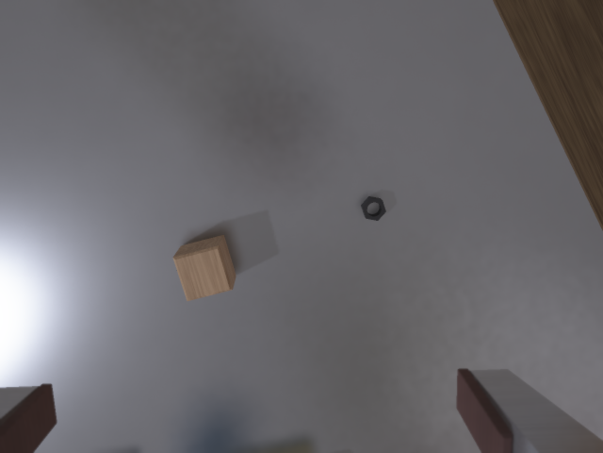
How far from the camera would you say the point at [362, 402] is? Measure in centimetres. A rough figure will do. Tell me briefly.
The point at [362, 402] sits 36 cm from the camera.
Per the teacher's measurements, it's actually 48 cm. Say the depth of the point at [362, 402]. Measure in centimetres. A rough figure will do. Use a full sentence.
Measured from the camera, the point at [362, 402] is 48 cm away.
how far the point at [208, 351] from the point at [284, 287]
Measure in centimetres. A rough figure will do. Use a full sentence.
A string stretched from the point at [208, 351] to the point at [284, 287] would measure 9 cm.
